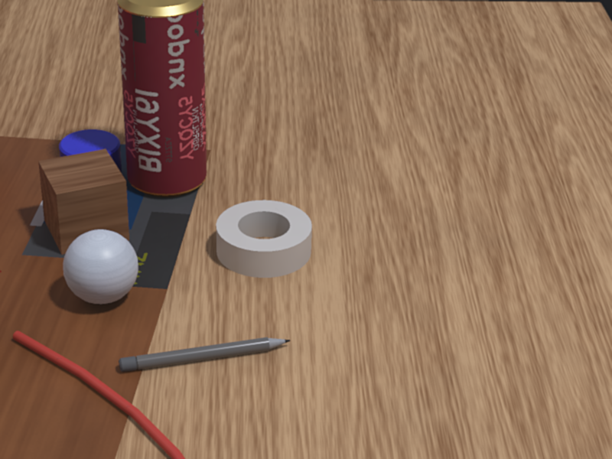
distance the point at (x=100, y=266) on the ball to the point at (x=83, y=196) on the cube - 0.07 metres
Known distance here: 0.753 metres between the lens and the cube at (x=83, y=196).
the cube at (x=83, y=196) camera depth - 0.753 metres
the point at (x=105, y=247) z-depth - 0.705 metres
